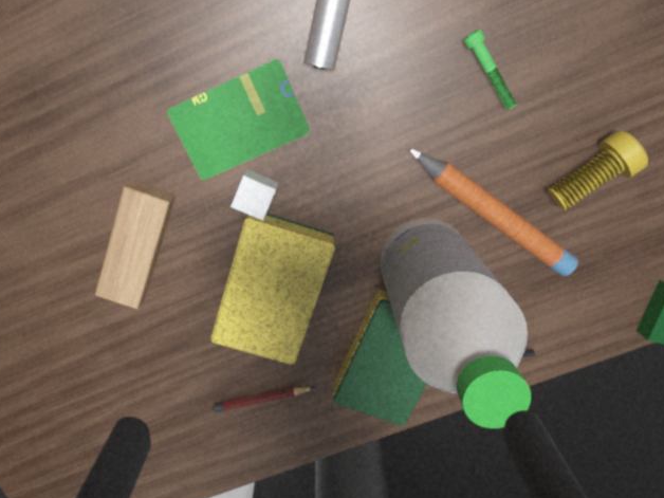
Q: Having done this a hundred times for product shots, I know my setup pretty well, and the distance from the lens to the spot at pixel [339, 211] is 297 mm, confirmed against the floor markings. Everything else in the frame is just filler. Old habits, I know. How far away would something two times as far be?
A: 594 mm
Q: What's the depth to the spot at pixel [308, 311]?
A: 292 mm
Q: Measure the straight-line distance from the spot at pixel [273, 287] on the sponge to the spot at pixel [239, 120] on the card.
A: 87 mm
